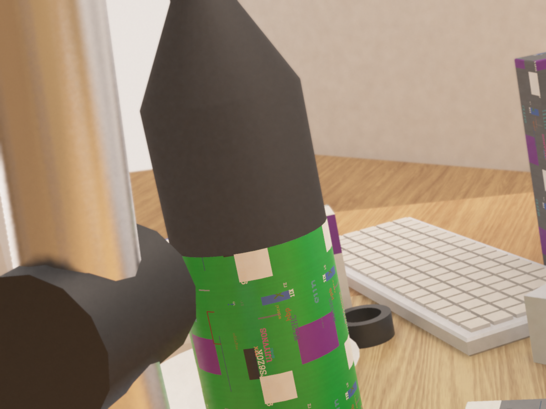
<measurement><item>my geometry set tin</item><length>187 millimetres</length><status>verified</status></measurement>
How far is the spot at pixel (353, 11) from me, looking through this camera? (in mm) ~4813 millimetres
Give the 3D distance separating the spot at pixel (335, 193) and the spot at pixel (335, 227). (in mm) ~3589 millimetres
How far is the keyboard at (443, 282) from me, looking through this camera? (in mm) ~864 millimetres
